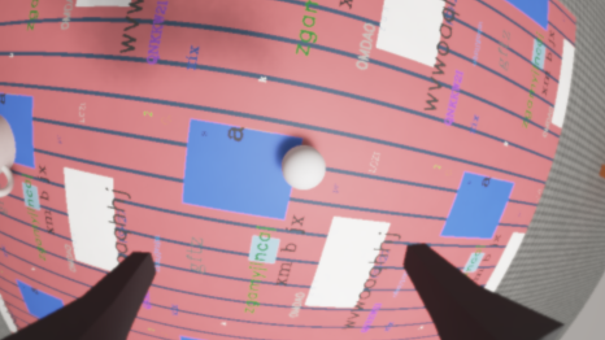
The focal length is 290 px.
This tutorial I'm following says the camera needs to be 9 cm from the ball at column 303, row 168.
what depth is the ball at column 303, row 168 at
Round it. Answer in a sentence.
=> The camera is separated from the ball at column 303, row 168 by 26 cm.
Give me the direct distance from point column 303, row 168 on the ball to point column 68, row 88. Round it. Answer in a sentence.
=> Taking depth into account, point column 303, row 168 on the ball and point column 68, row 88 are 28 cm apart.
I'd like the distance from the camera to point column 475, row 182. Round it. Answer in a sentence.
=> The z-distance from the camera to point column 475, row 182 is 34 cm.
